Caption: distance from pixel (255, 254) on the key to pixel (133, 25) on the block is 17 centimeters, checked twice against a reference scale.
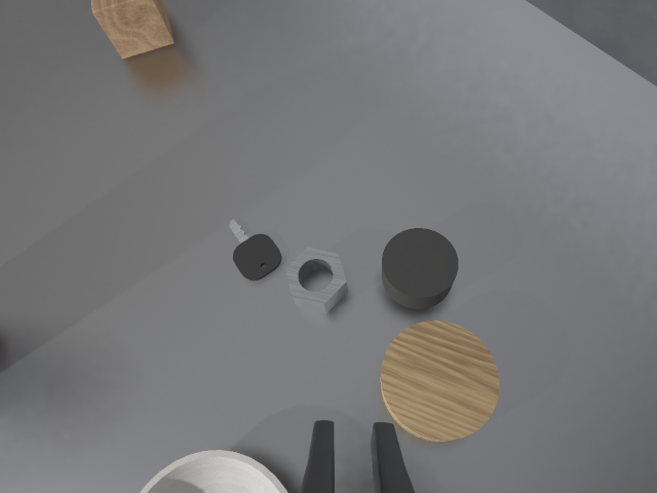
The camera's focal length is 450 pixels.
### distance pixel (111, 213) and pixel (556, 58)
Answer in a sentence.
Measured in 3D, the distance from pixel (111, 213) to pixel (556, 58) is 26 centimeters.

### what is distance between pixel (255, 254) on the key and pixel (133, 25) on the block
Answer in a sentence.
Taking depth into account, pixel (255, 254) on the key and pixel (133, 25) on the block are 17 centimeters apart.

